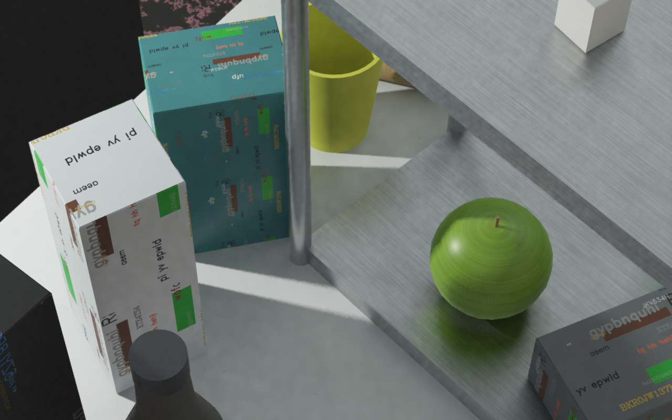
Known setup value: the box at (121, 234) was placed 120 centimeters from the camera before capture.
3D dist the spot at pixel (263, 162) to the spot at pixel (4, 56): 80.2 centimeters
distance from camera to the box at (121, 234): 120 centimeters
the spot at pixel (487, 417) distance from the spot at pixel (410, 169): 27.5 centimeters
